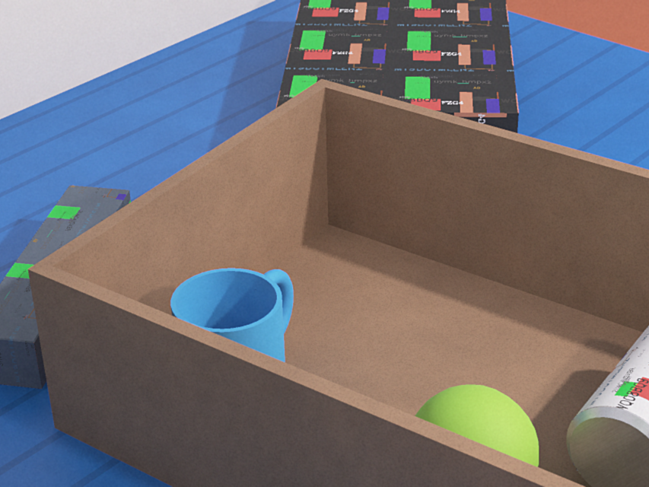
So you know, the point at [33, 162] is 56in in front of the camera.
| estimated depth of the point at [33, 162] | 56in |
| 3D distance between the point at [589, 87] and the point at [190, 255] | 25in |
